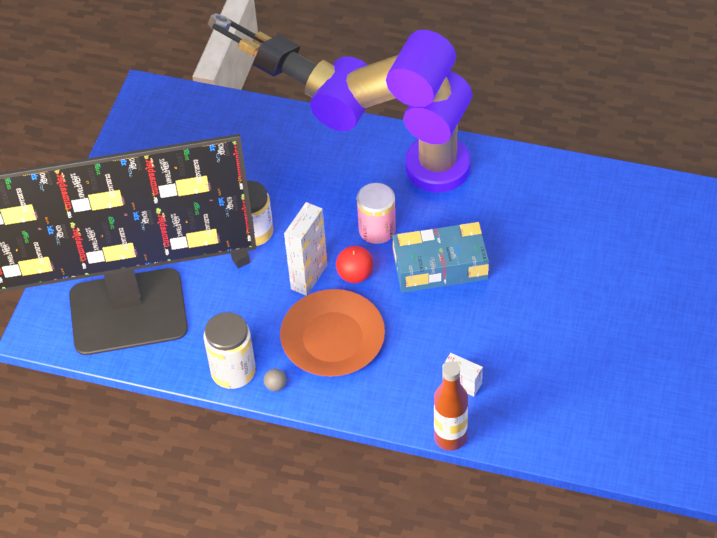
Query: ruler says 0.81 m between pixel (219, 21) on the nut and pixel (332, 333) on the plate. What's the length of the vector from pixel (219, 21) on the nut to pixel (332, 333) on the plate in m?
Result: 0.81 m
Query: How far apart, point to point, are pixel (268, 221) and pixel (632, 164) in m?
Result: 0.91 m
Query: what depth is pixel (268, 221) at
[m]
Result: 3.94 m
